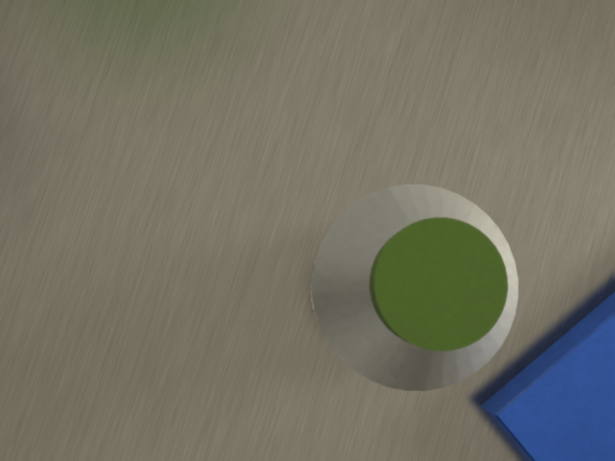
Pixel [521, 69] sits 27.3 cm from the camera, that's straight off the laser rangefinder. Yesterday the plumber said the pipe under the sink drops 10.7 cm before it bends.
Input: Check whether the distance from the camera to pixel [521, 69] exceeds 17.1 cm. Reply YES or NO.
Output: YES
